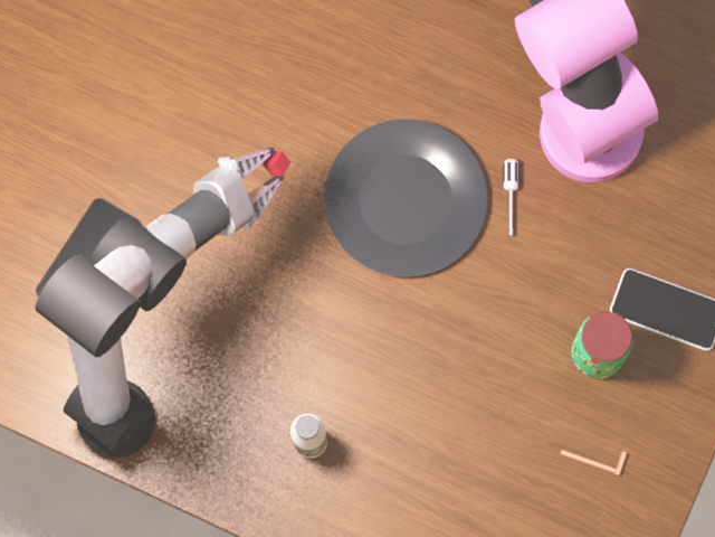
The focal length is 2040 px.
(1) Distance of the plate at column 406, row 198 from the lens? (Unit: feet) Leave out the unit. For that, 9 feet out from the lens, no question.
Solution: 9
